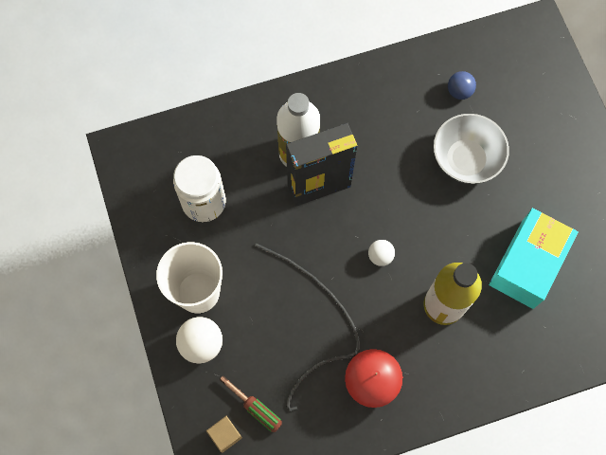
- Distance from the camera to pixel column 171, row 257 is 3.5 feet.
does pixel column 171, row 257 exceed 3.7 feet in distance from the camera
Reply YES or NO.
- NO
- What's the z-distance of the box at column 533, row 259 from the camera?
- 3.6 feet
